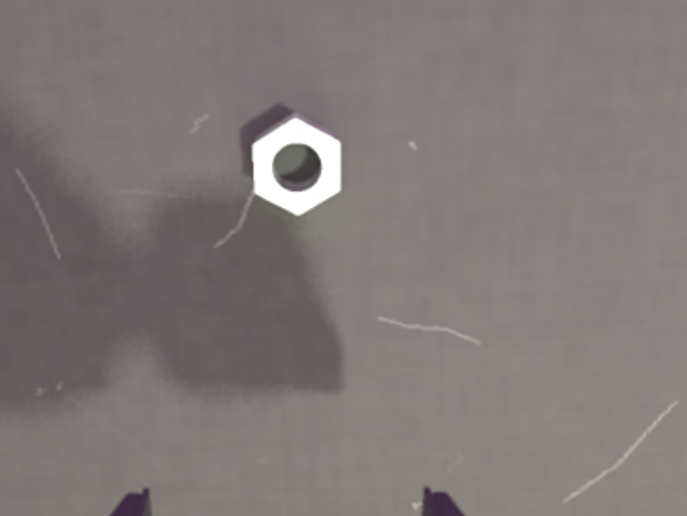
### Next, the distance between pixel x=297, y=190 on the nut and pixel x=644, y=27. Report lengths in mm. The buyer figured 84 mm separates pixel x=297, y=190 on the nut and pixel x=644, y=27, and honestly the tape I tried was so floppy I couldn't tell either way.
72

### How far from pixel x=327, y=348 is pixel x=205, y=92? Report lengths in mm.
61

